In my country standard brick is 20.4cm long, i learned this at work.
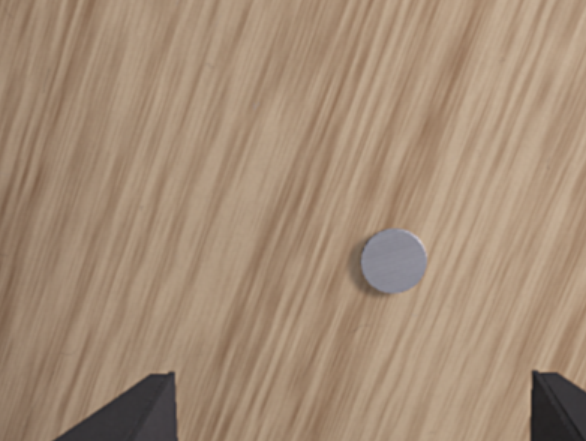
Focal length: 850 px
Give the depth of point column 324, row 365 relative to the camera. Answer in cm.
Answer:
Approximately 24.7cm.
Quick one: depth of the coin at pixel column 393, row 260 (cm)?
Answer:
23.9cm from the camera.
